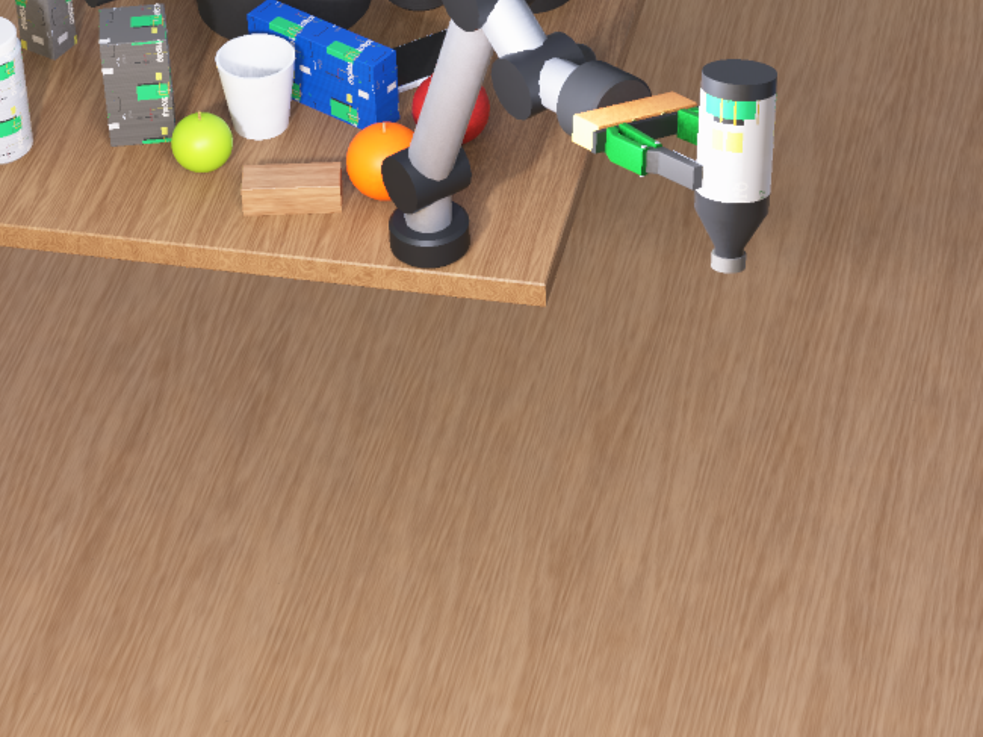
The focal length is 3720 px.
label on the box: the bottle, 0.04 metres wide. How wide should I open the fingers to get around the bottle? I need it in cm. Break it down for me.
Real size = 4.0 cm, as given
So the width is 4.0 cm.
